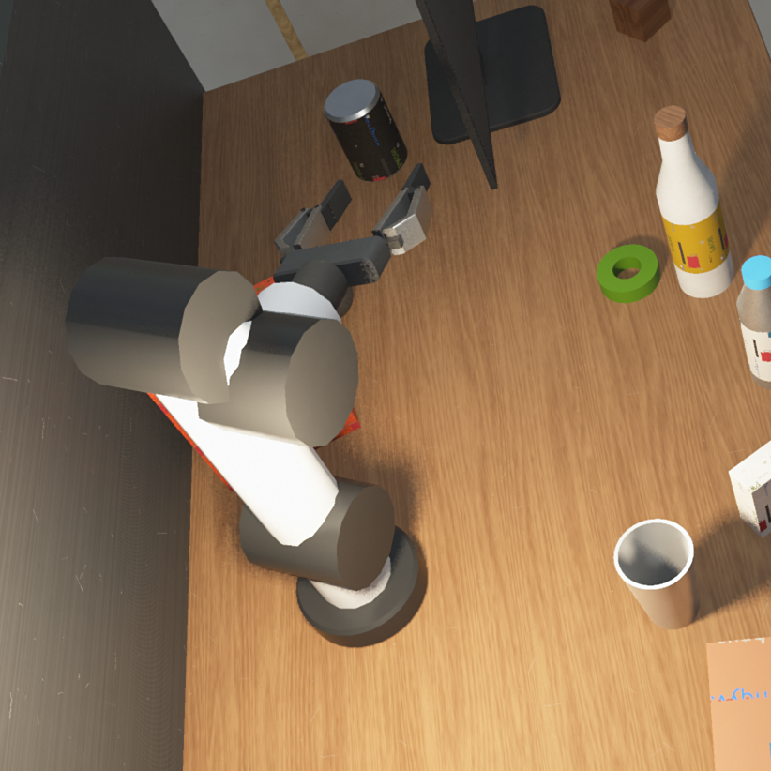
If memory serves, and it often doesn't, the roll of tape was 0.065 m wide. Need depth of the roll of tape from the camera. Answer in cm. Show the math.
Real size ≈ 6.6 cm
Opposite edges: (600, 283), (657, 264)
Size in pixels = √((657 − 600)² + (283 − 264)²) = 60 px
Focal length ≈ 1290 px
Distance from the camera = focal length × real size / size in pixels = 1290 × 6.6 / 60 = 141.9 cm
